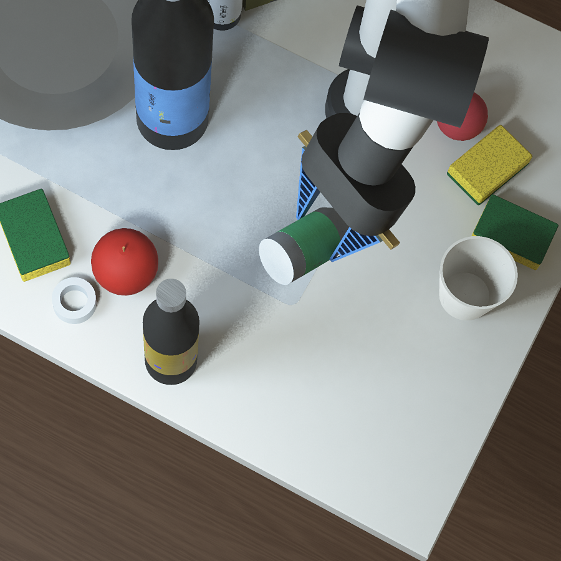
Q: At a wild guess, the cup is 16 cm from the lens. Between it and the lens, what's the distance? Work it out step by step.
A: True size: about 9.1 cm
Opposite edges: (439, 277), (516, 279)
Size in pixels = sqrt((516 - 439)^2 + (279 - 277)^2) = 77 px
Focal length: about 1450 px
Distance = focal length * true size / size in pixels = 1450 * 9.1 / 77 = 171.4 cm
